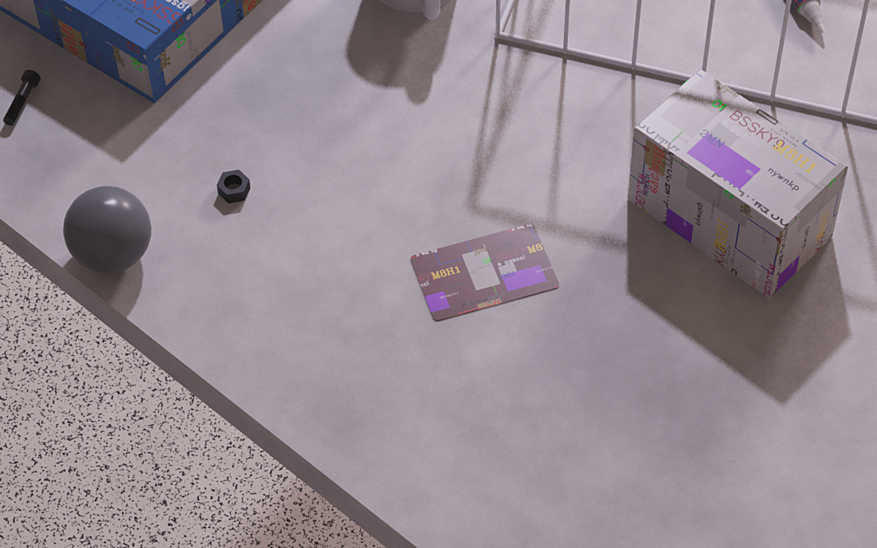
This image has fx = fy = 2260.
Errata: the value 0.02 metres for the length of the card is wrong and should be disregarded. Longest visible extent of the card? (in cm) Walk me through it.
Depth ≈ 147.2 cm
Edge pixels: (422, 289), (546, 254)
Apparent size = √((546 − 422)² + (289 − 254)²) = 129 px
Physical size = depth × apparent size ÷ focal length = 147.2 × 129 ÷ 2260 = 8.4 cm
